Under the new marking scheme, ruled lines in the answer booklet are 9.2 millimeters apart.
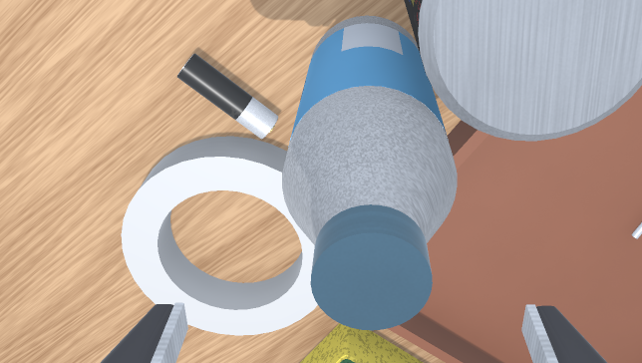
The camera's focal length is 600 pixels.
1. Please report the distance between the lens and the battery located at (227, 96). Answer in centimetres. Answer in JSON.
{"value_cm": 28.8}
